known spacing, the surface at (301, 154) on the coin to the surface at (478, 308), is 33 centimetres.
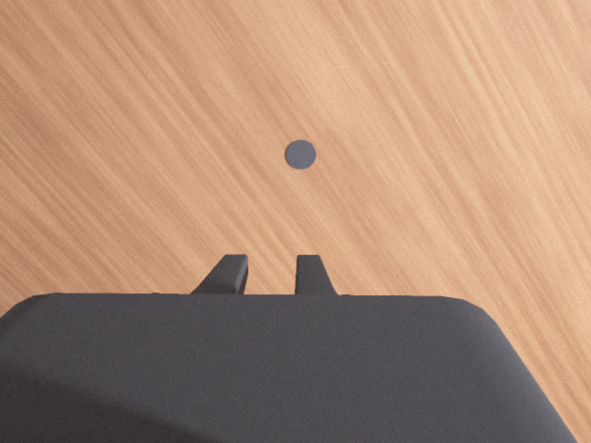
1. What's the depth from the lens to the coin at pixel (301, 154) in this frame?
40 centimetres.
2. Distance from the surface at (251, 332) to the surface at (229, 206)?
36 centimetres.
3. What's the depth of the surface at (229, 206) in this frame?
42 centimetres.
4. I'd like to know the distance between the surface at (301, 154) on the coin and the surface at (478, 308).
33 centimetres.
